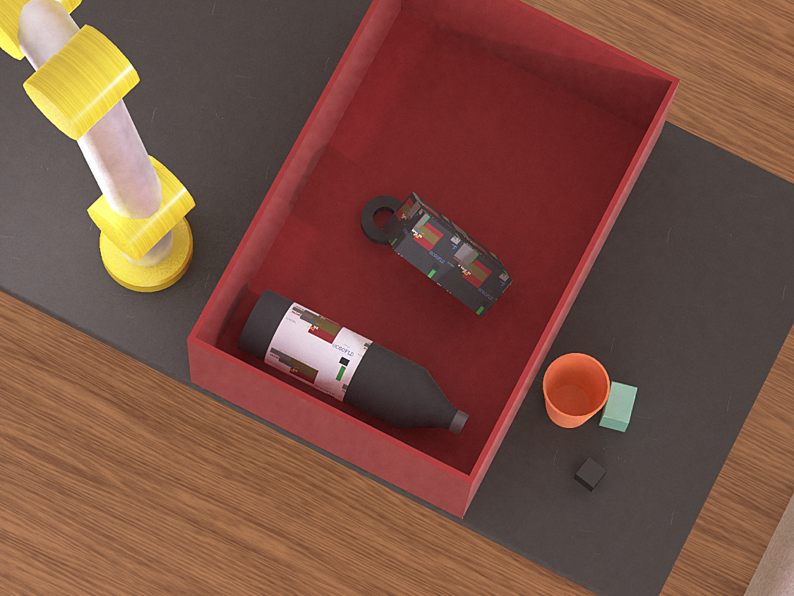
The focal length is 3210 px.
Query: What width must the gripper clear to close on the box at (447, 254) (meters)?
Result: Approximately 0.08 m
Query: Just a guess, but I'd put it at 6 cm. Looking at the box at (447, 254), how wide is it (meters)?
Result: Approximately 0.08 m
